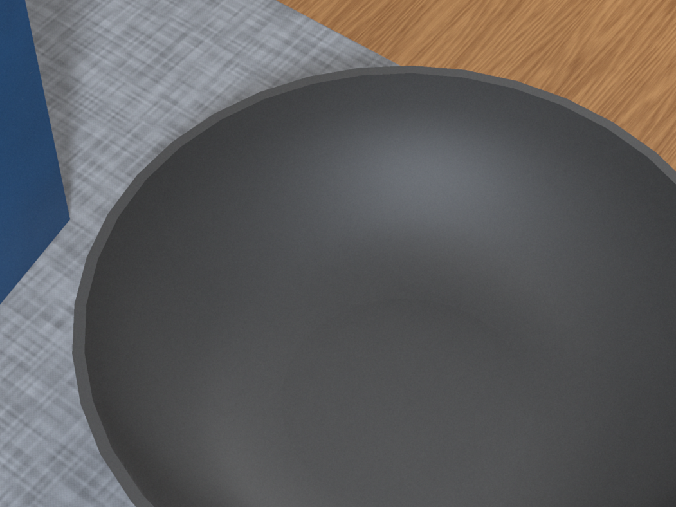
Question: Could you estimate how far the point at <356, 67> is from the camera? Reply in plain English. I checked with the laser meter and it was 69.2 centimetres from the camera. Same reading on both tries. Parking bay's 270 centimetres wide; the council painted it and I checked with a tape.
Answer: You said it's 69.2 centimetres.

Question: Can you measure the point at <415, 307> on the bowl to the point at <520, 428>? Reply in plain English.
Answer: 6.6 centimetres

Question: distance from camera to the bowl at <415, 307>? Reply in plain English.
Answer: Depth: 60.5 centimetres.

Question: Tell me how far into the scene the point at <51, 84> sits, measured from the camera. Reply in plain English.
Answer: It's 68.4 centimetres away.

